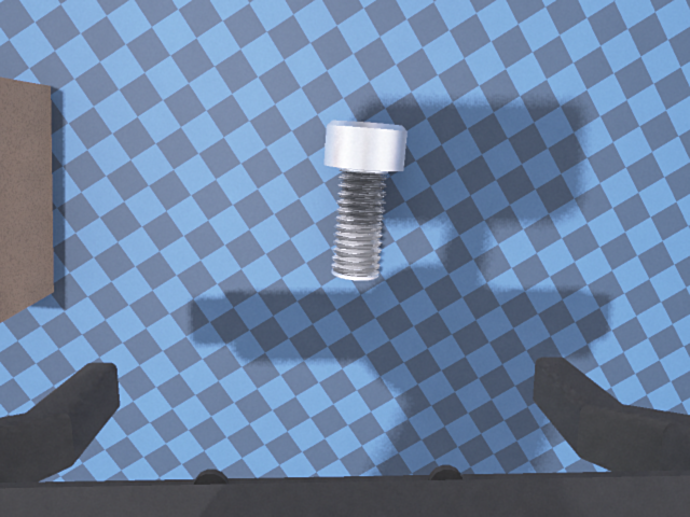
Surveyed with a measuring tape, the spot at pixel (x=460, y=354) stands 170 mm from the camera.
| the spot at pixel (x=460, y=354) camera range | 170 mm. |
